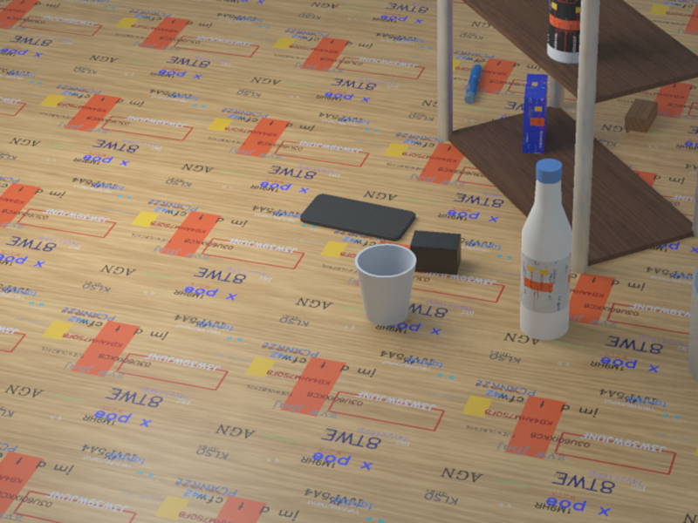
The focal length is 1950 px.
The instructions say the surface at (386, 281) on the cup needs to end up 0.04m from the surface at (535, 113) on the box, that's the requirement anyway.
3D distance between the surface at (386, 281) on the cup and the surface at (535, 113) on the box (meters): 0.46
